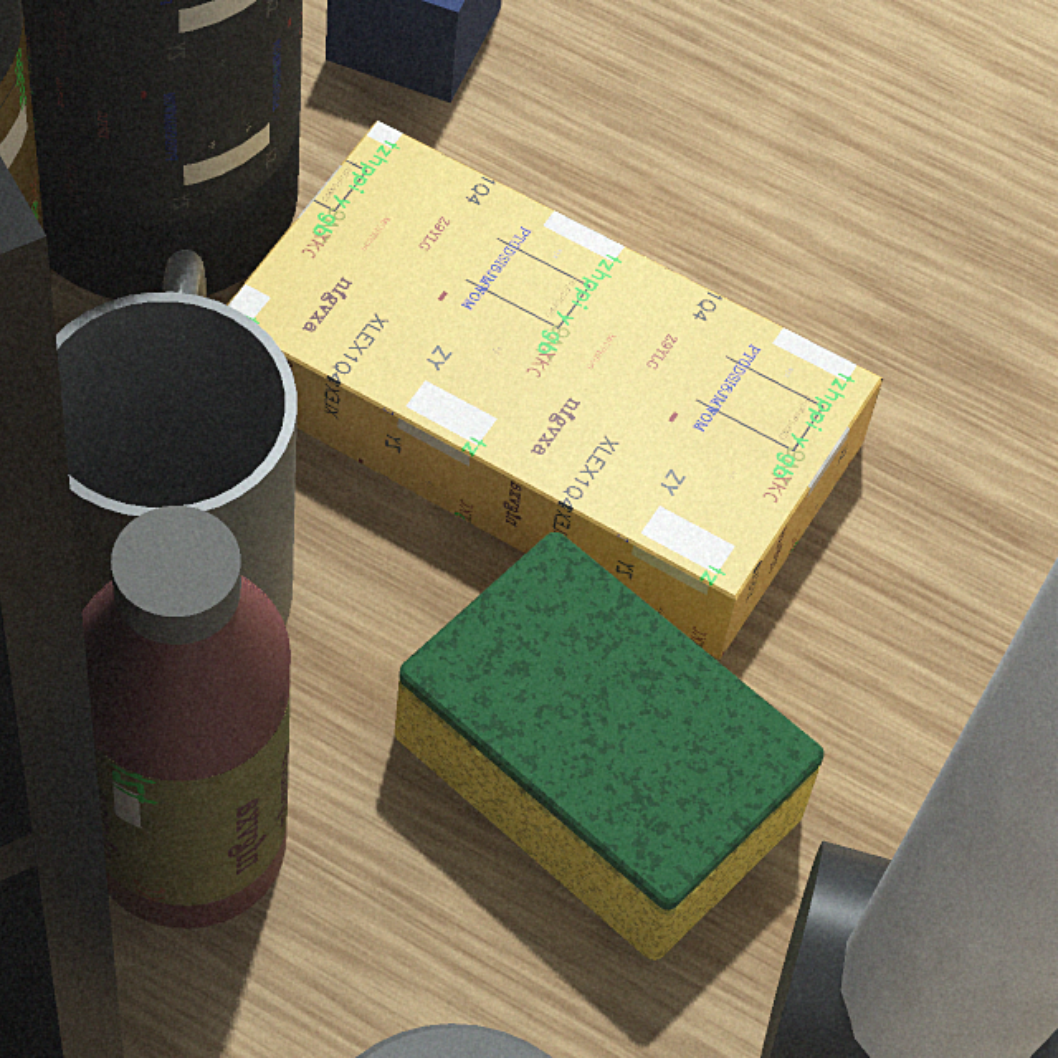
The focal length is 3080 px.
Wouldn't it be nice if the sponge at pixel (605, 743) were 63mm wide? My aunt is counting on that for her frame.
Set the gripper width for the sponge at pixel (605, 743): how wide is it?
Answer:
Approx. 71mm.
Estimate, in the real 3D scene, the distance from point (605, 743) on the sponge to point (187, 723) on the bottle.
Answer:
Approx. 133mm.
